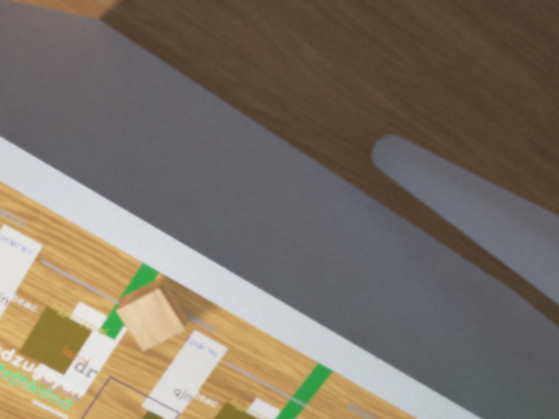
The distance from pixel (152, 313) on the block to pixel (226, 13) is 91 centimetres.
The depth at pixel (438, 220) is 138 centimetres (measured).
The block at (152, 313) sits 42 centimetres from the camera.
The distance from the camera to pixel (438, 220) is 138 centimetres.
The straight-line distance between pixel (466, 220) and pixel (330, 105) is 52 centimetres.
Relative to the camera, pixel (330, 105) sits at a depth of 126 centimetres.
